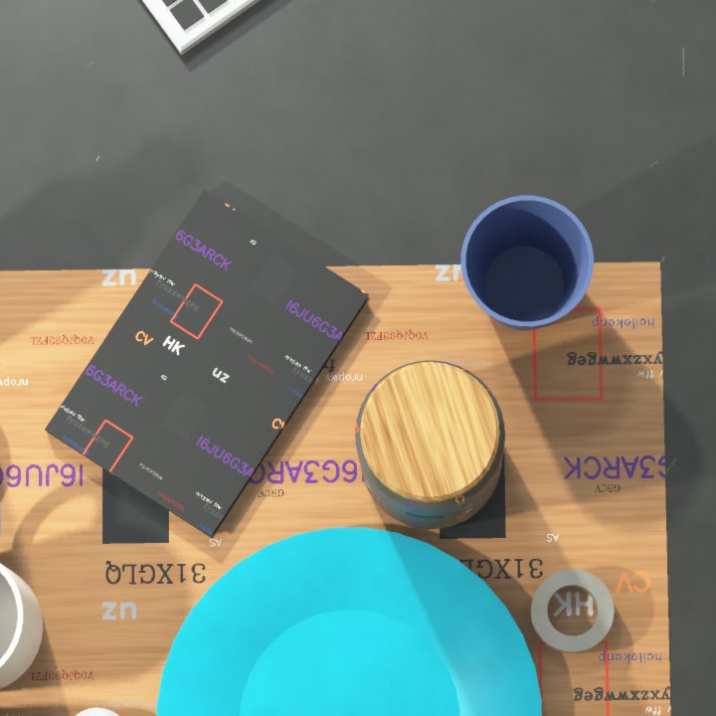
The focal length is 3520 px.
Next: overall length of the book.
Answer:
Roughly 18 cm.
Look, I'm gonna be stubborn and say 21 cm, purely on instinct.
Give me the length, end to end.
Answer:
Roughly 18 cm.
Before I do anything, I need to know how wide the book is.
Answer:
Roughly 13 cm.
